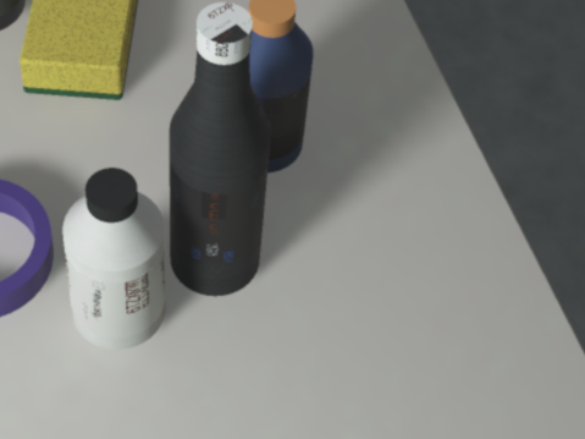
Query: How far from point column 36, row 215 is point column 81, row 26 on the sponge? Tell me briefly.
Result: I'd say 0.16 metres.
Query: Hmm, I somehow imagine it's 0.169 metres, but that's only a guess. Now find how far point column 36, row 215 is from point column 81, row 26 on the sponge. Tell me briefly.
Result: It comes to 0.16 metres.
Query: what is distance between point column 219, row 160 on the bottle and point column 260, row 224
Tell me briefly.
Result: Looks like 0.093 metres.
